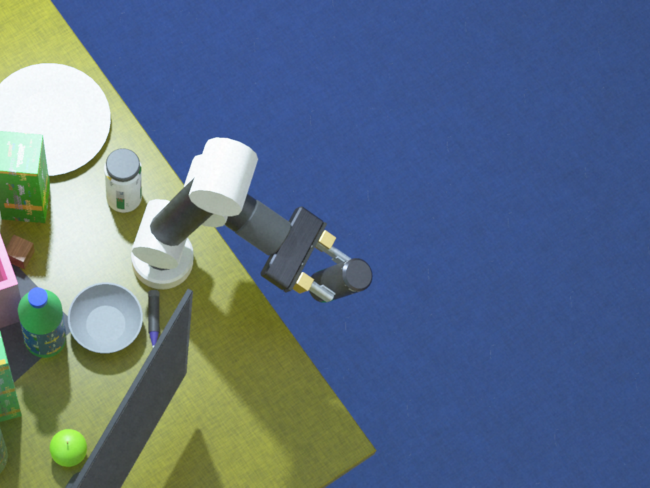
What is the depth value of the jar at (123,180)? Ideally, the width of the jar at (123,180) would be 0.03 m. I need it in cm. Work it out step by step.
Actual span: about 5.9 cm
Opposite edges: (105, 180), (141, 180)
Span in pixels = 141 - 105 = 36 px
Focal length: about 1580 px
Depth = focal length * actual span / span in pixels = 1580 * 5.9 / 36 = 258.9 cm
